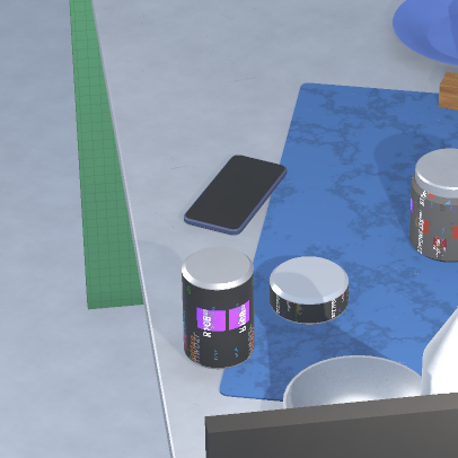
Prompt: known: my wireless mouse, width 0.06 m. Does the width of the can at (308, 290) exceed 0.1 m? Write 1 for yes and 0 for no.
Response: 0

